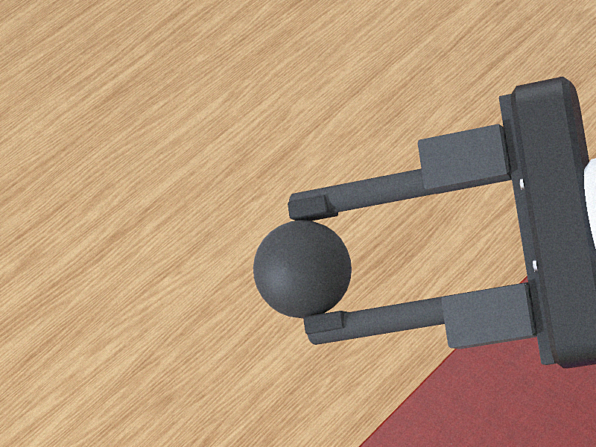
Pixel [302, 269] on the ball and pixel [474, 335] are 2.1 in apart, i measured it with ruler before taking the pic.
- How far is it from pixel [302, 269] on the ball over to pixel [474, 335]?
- It comes to 2.1 in.
